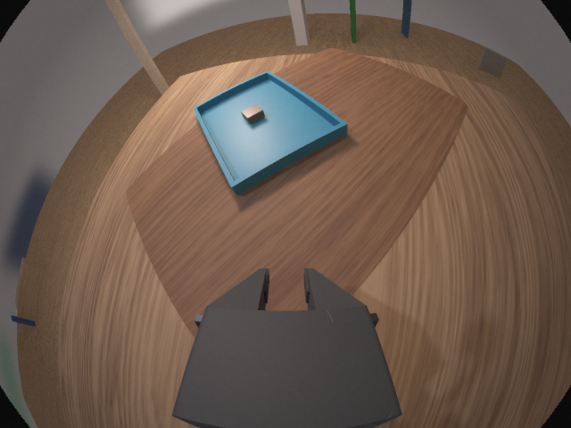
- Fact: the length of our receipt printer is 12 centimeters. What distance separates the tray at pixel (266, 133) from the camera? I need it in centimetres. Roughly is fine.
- roughly 29 centimeters
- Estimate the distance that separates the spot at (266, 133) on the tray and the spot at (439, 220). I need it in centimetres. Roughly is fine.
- roughly 26 centimeters
